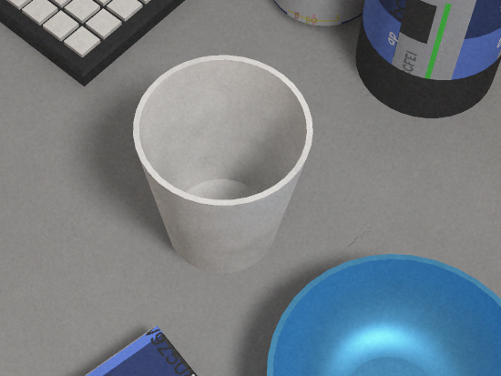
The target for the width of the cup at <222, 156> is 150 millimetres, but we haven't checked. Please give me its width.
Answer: 86 millimetres
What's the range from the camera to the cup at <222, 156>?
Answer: 622 millimetres
